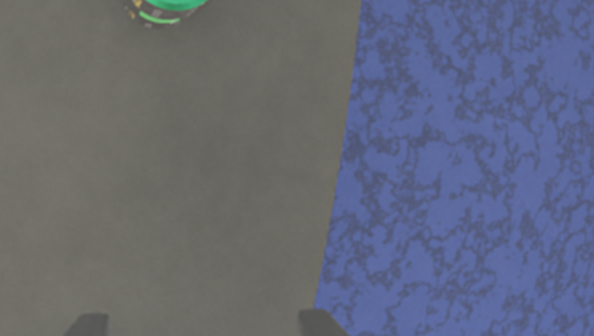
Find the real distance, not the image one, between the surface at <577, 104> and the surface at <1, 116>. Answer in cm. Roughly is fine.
About 195 cm.
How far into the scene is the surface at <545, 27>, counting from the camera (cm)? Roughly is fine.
About 175 cm.
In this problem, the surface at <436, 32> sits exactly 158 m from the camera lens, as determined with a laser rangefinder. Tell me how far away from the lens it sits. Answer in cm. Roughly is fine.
That 158 m doesn't fit this picture. I'd estimate 158 cm.
